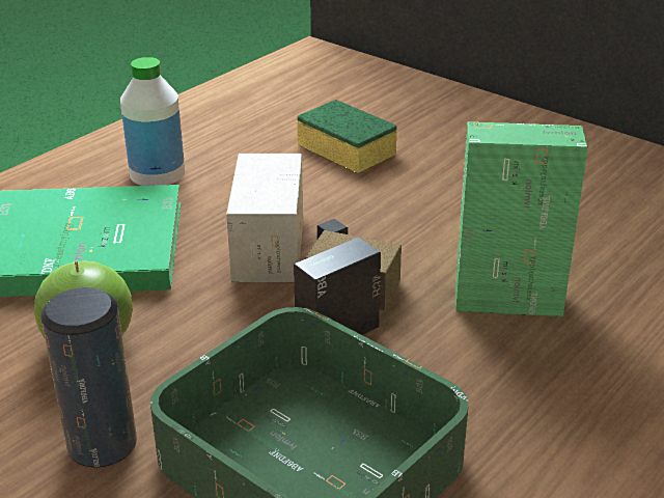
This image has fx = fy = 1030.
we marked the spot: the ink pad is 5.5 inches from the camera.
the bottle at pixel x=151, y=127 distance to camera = 43 inches
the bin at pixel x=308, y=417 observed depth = 32.1 inches
